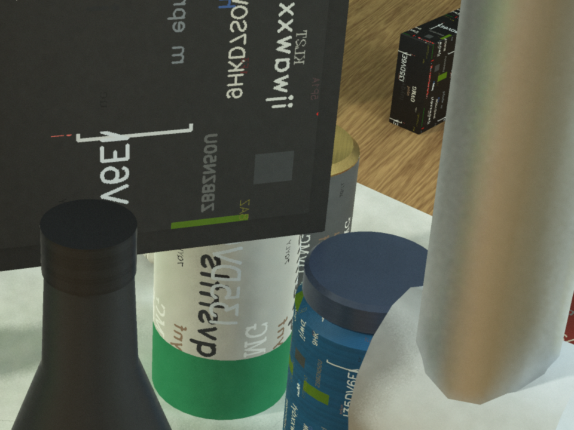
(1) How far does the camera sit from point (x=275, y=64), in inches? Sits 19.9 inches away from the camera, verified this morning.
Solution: 19.9 inches.
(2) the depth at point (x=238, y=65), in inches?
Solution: 19.7 inches.
